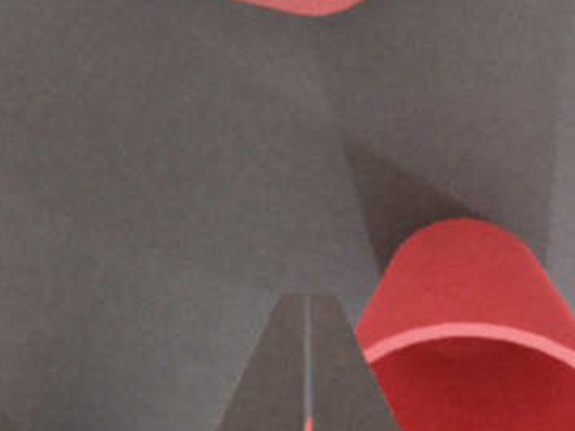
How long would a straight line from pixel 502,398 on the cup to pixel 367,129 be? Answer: 10.2 centimeters
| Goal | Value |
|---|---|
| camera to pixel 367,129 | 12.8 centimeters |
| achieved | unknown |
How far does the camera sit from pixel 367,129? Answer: 23.7 centimeters
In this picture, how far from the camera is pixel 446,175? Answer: 23.6 centimeters
